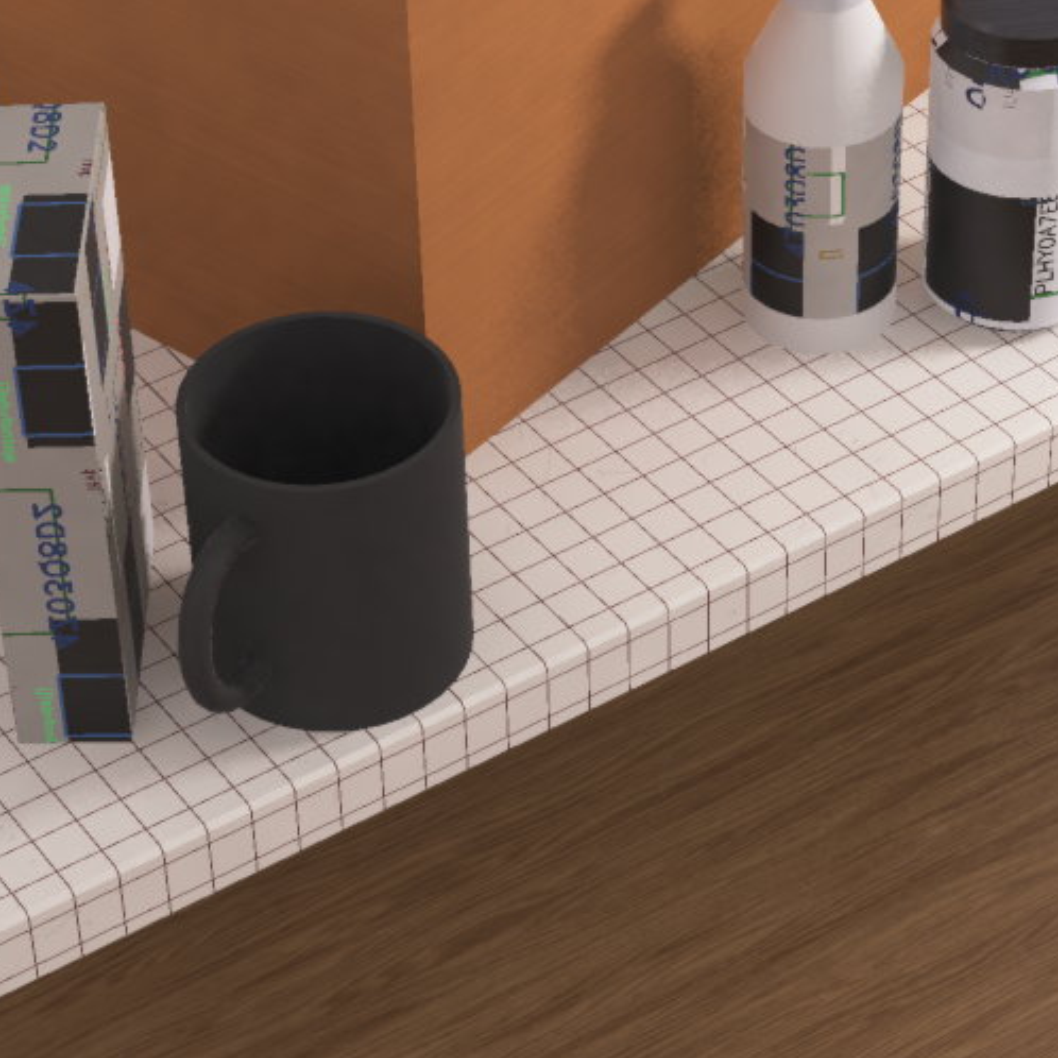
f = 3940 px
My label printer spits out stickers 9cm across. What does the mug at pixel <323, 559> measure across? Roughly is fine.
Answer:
8cm
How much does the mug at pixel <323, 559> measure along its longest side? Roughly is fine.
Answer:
13cm
